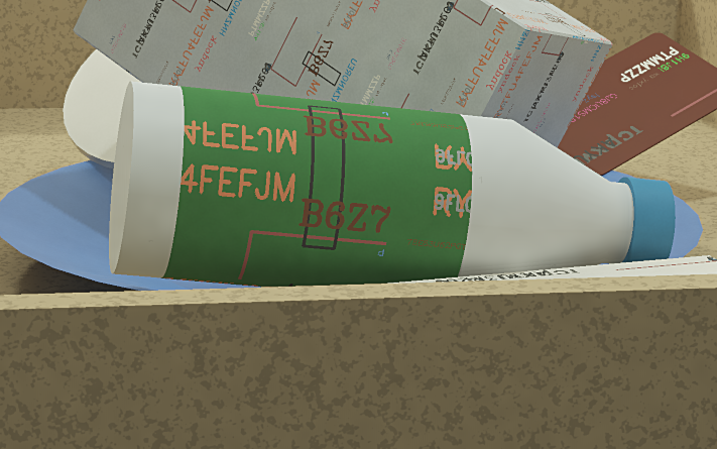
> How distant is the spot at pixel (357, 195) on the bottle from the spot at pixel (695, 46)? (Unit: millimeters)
approx. 489 mm
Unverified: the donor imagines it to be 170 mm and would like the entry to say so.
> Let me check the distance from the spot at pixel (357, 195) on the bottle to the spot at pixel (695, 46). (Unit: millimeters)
approx. 489 mm
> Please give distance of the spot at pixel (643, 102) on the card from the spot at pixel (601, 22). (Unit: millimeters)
approx. 216 mm
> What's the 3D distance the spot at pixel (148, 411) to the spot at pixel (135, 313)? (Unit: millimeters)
approx. 24 mm
